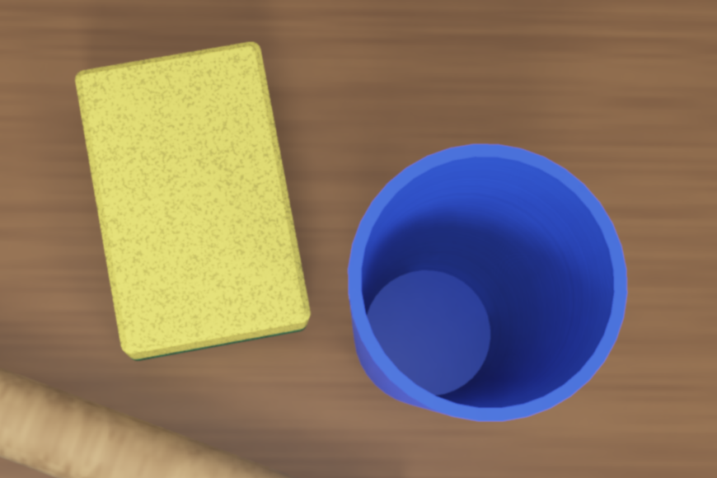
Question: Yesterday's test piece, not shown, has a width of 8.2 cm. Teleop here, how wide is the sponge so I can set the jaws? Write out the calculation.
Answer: Distance ≈ 39.6 cm
Endpoints: (99, 217), (285, 184)
Span in pixels = √((285 - 99)² + (217 - 184)²) = 189 px
Focal length ≈ 1330 px
Actual span = distance · span in pixels / focal length = 39.6 · 189 / 1330 = 5.6 cm
